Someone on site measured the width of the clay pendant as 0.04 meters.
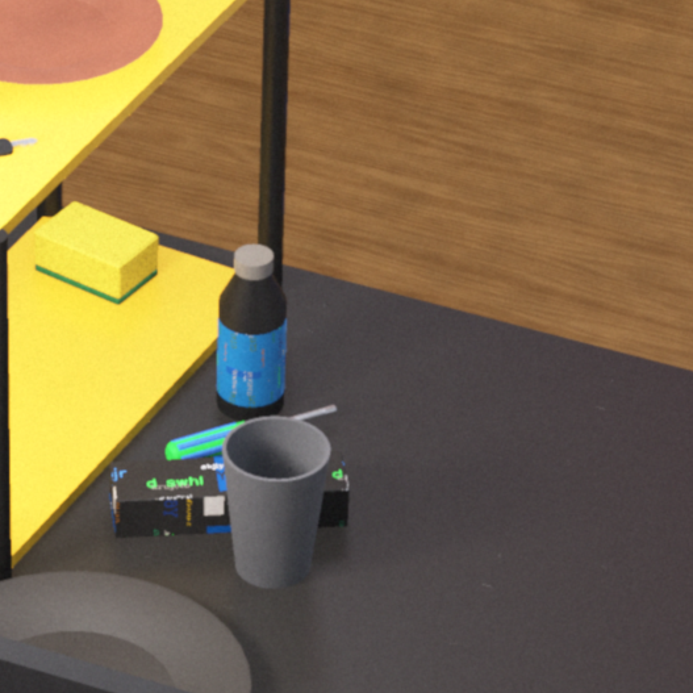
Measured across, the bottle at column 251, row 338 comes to 0.05 meters.
